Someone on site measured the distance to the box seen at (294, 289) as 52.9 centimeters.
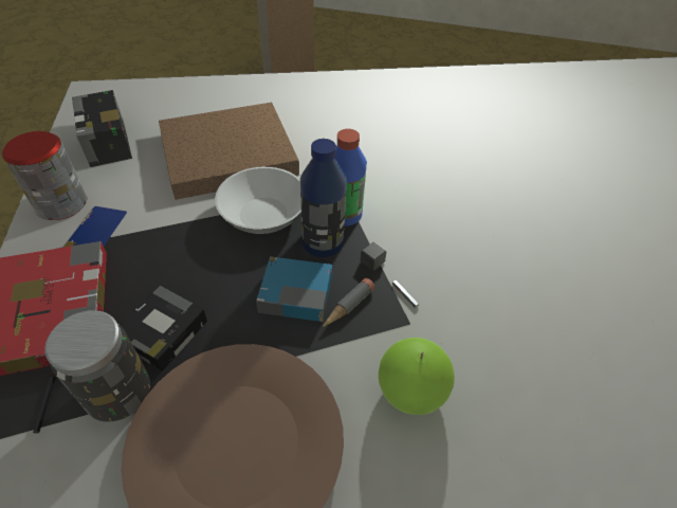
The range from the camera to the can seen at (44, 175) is 56.7 centimeters.
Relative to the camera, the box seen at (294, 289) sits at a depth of 52.9 centimeters.
